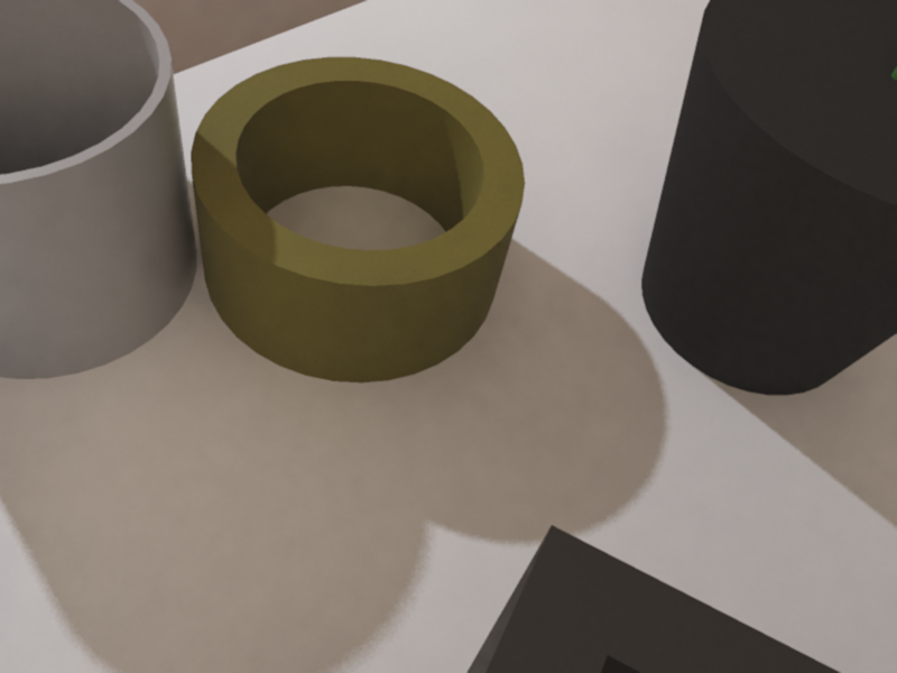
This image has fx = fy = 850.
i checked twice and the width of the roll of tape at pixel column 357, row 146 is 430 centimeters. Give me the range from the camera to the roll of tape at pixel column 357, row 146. Around 30.6 centimeters.
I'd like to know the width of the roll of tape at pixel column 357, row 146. I think there's been a mix-up: it looks like 9.4 centimeters, not 430 centimeters.
